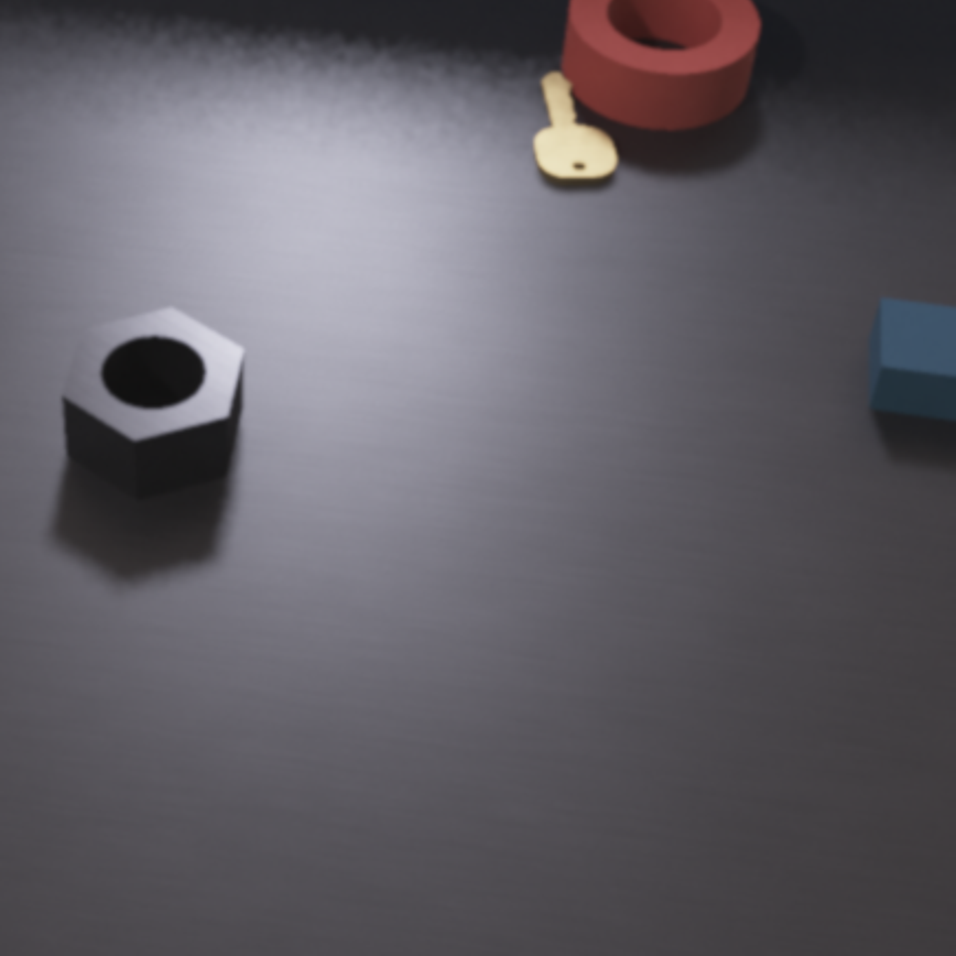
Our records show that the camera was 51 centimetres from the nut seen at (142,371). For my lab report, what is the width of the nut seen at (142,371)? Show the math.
Distance from the camera = 51.0 cm (given)
Edges: (62, 404), (241, 404)
Apparent span = 241 - 62 = 179 px
Focal length ≈ 2230 px
True span = distance from the camera × apparent span / focal length = 51.0 × 179 / 2230 = 4.1 cm
